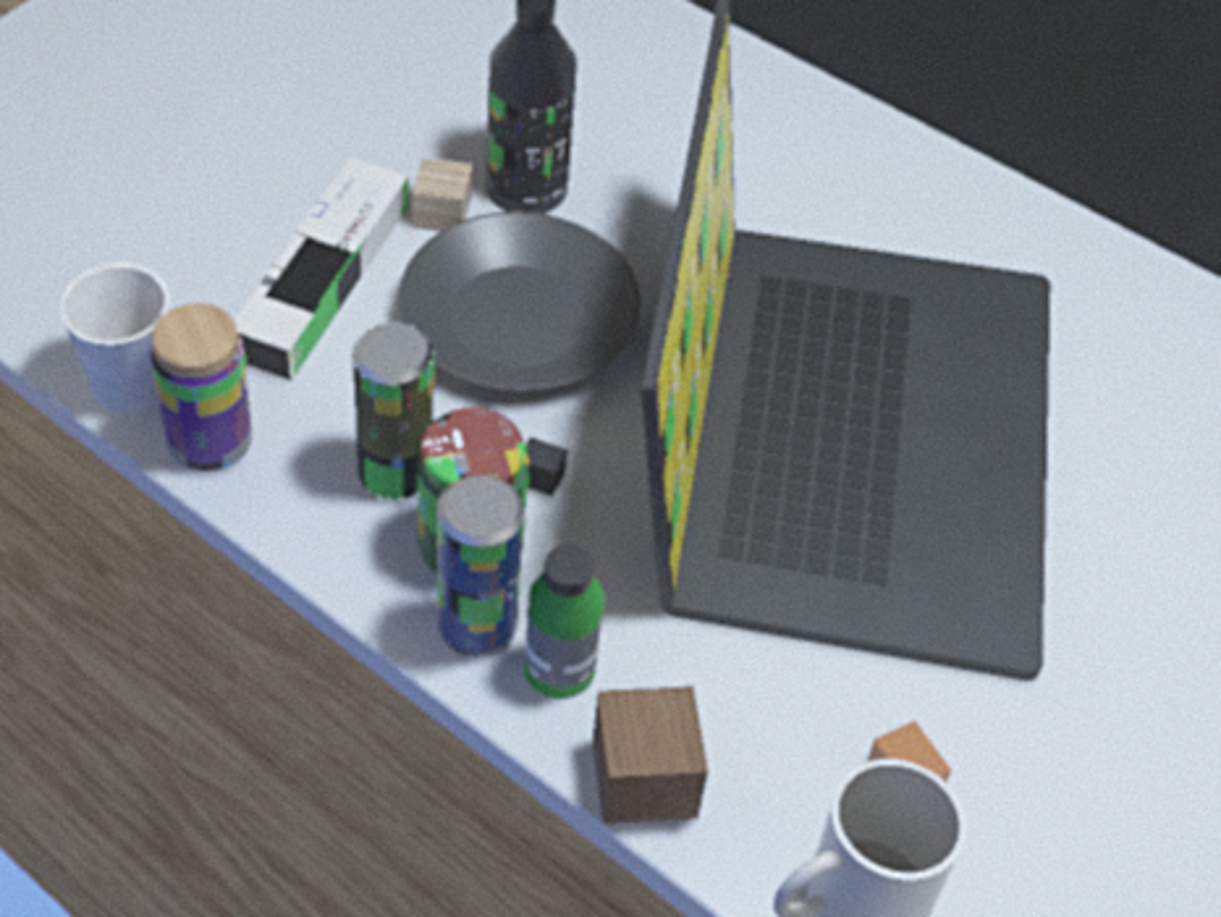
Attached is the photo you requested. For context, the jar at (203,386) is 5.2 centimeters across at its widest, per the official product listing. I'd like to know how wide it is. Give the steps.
Real span = 5.2 cm (given)
Answer: 5.2 cm
